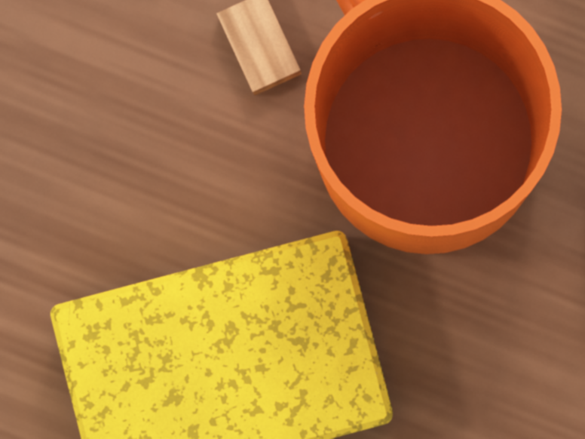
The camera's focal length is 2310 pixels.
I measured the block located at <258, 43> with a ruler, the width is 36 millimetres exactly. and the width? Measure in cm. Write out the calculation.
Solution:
Actual span = 3.6 cm (as stated)
Answer: 3.6 cm
